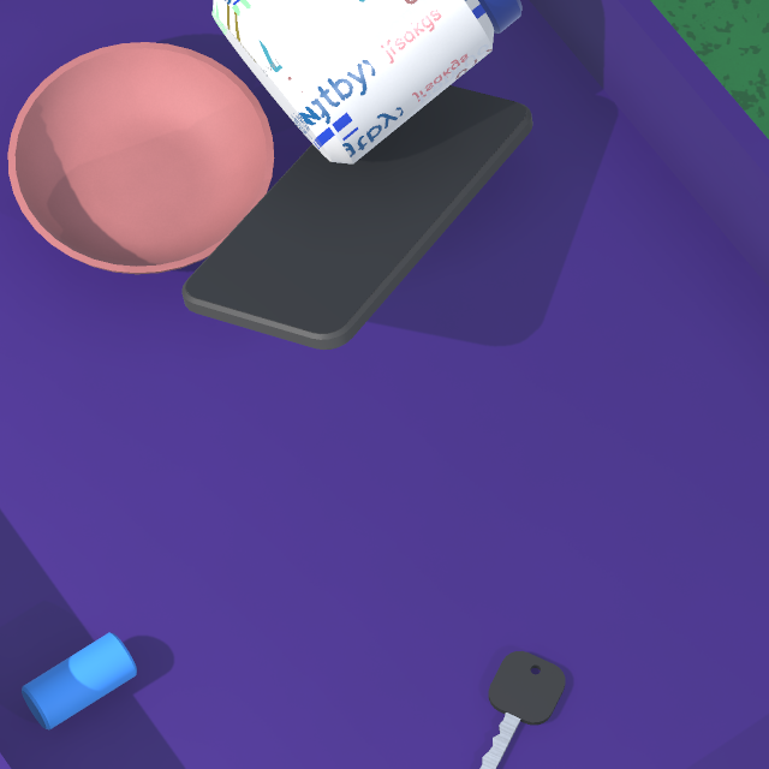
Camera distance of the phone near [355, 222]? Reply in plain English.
I'd say 1.51 m.
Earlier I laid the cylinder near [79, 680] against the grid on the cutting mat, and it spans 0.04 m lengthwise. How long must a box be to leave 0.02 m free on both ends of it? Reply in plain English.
That would be 0.08 m.
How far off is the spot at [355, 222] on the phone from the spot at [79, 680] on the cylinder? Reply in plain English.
I get 0.2 m.
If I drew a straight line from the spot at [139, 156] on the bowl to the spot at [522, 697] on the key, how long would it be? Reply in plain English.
It comes to 0.26 m.
